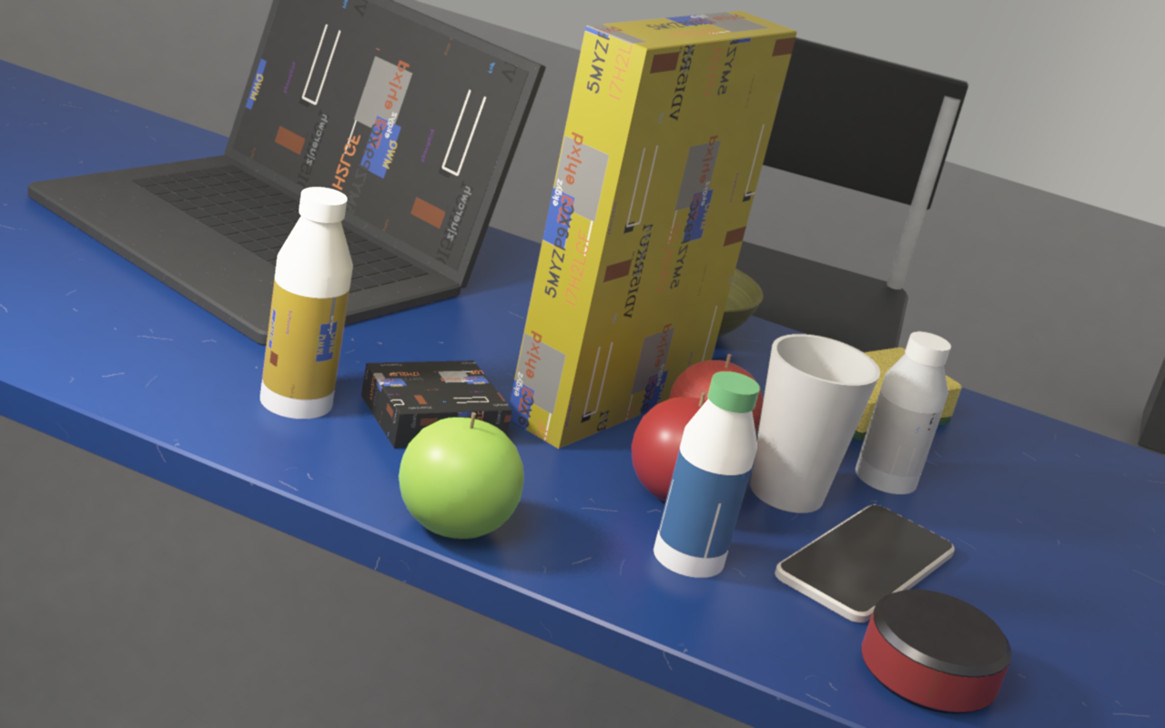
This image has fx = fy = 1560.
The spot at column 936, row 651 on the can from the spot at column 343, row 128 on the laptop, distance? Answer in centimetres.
About 74.3 cm, straight-line.
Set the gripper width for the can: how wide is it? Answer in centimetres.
Approximately 8.2 cm.
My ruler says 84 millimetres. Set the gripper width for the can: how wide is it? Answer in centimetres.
That's given as 8.4 cm.
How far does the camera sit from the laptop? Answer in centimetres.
142.7 cm.
